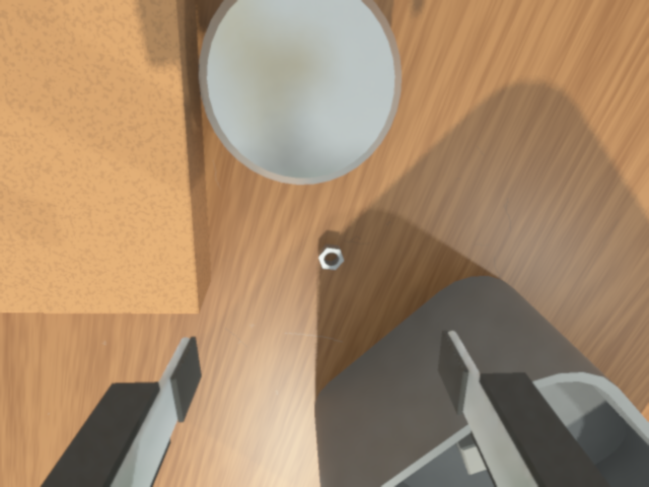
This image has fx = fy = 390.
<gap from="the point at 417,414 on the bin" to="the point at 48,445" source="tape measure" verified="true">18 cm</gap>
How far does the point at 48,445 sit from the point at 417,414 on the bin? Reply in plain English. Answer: A straight line from the point at 417,414 on the bin to the point at 48,445 would be 18 cm long.
